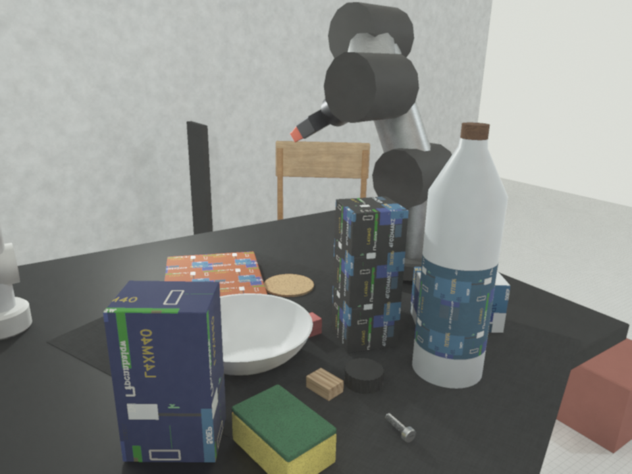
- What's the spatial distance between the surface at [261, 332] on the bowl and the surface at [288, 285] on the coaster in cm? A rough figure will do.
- approximately 17 centimetres
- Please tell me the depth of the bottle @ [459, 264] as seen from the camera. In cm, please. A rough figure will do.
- approximately 57 centimetres
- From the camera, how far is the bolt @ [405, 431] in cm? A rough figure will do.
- approximately 52 centimetres
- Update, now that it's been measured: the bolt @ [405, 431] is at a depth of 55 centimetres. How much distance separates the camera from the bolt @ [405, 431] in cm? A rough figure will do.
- 55 centimetres
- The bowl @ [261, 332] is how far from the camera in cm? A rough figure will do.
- approximately 76 centimetres
